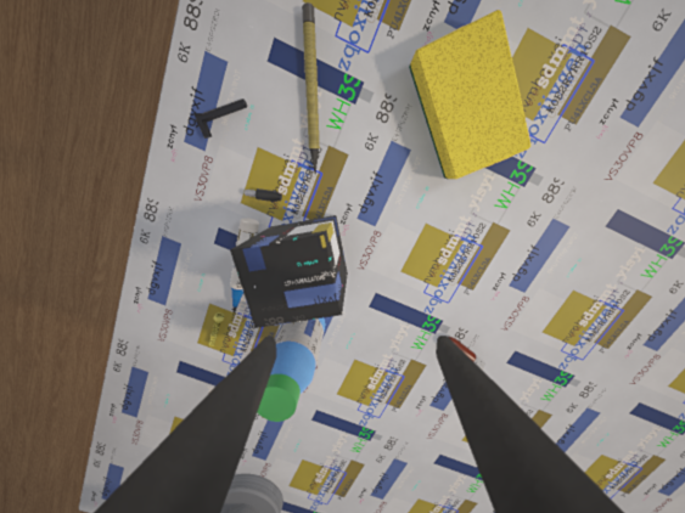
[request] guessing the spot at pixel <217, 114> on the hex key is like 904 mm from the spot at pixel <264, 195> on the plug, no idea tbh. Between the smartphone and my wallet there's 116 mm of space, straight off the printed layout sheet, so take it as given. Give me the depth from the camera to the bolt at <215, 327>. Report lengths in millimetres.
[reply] 293
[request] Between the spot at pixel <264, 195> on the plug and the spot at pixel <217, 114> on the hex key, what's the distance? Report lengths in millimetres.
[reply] 74
